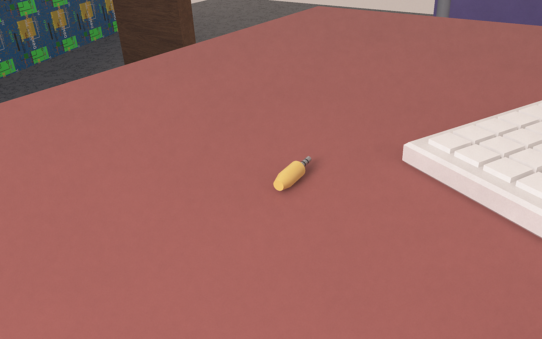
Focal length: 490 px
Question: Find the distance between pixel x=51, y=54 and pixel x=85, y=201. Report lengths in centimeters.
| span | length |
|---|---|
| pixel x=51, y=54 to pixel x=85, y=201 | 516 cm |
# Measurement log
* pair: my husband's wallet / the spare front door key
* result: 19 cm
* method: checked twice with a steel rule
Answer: 516 cm.

